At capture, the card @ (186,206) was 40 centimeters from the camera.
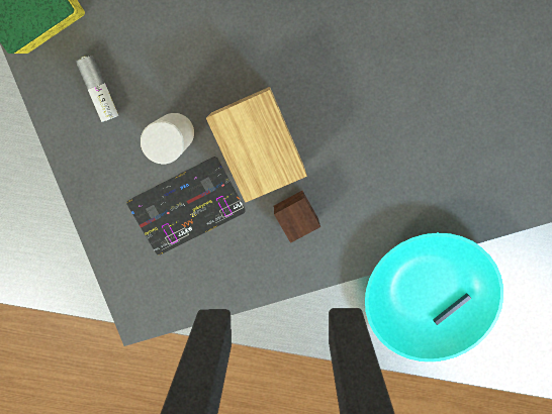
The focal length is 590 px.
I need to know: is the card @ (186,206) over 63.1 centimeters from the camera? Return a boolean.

False

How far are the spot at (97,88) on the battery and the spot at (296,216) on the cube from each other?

15 centimeters

